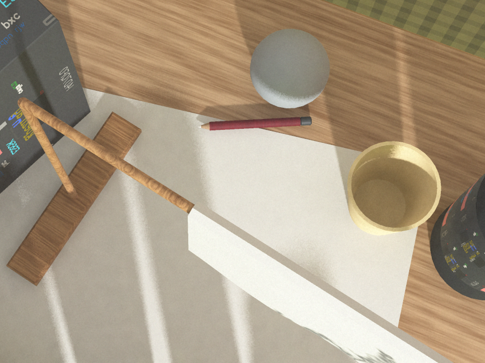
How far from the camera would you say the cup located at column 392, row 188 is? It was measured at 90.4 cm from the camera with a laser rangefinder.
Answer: You said it's 90.4 cm.
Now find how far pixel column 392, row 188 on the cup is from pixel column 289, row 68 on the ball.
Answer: It comes to 13.8 cm.
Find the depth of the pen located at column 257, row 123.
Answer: Depth: 92 cm.
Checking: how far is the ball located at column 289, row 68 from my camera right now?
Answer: That's 87 cm.
